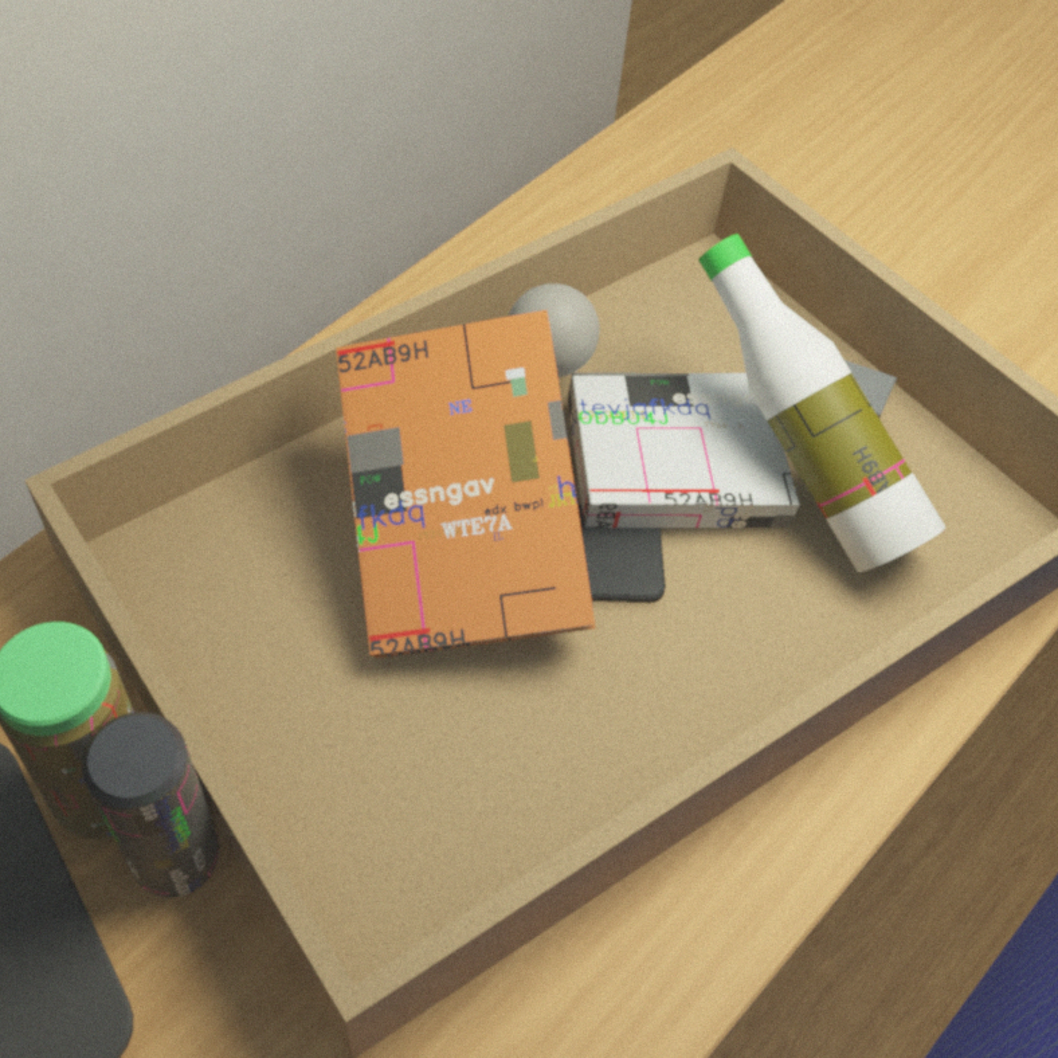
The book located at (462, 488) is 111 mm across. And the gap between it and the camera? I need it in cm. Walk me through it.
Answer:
True size = 11.1 cm (your figure)
Edge pixels: (353, 500), (571, 469)
Size in pixels = sqrt((571 - 353)**2 + (500 - 469)**2) = 220 px
Focal length ~ 1250 px
Distance = focal length * true size / size in pixels = 1250 * 11.1 / 220 = 63.1 cm
